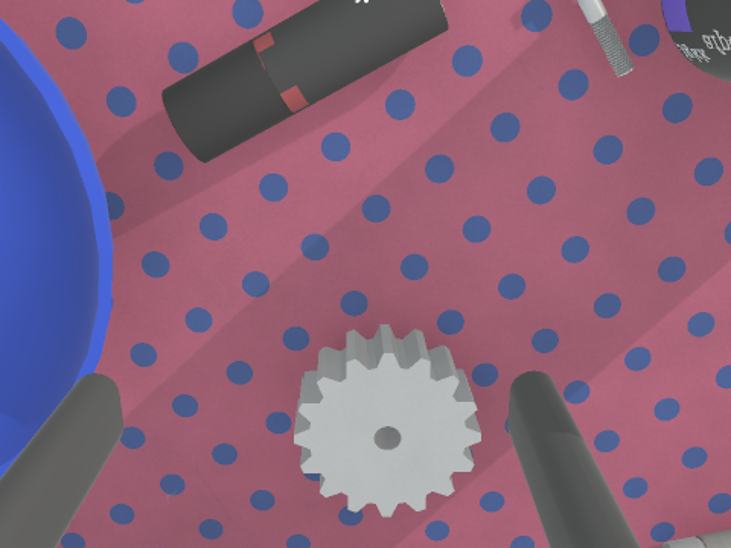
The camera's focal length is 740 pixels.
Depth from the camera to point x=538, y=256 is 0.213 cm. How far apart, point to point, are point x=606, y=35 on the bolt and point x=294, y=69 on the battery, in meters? 0.08 m
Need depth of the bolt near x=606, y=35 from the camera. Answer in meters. 0.188 m
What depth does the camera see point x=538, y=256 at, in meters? Roughly 0.213 m. The 0.213 cm figure must have the wrong number or unit.
